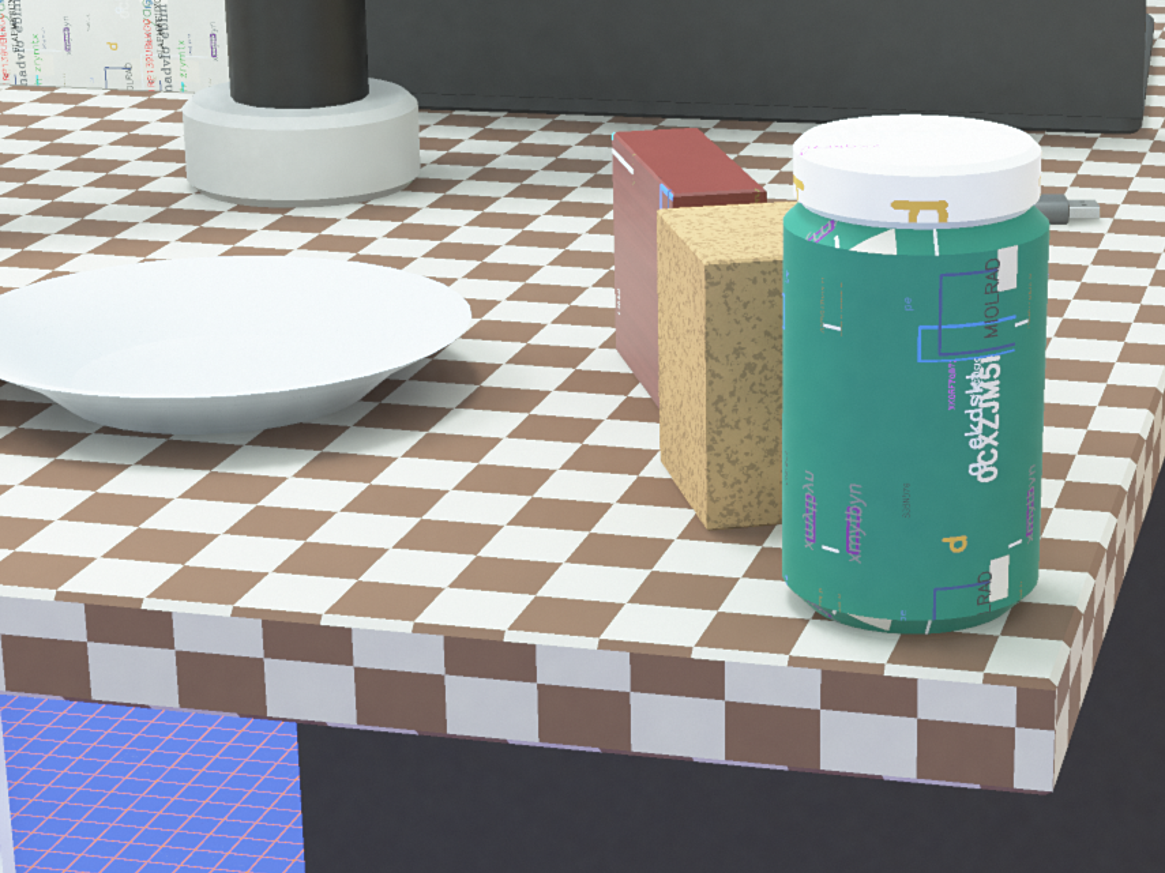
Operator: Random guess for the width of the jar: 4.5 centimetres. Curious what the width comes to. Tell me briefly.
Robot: It's about 6.3 centimetres across.
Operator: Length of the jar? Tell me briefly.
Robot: It's about 12.6 centimetres long.
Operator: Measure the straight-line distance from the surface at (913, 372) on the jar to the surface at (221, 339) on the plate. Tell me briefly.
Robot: Approximately 32.7 centimetres.
